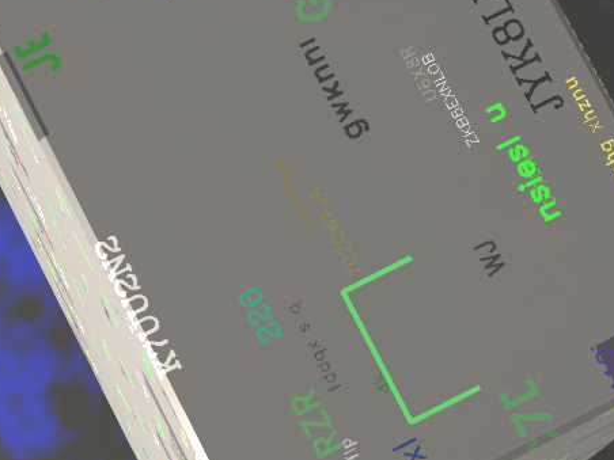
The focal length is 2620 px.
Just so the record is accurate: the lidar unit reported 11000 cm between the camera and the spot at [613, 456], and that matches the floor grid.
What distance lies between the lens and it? It looks closer to 57.2 cm, so I'd double-check that 11000 cm.
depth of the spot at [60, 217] About 30.5 cm.
